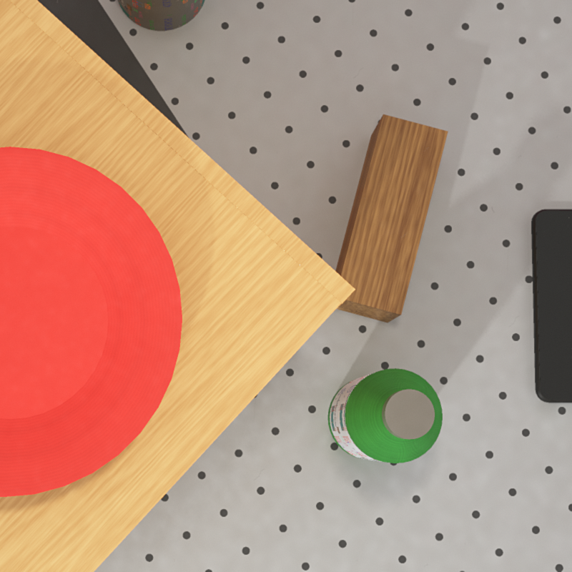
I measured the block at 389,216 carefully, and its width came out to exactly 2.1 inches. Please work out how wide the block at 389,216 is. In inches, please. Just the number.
2.1

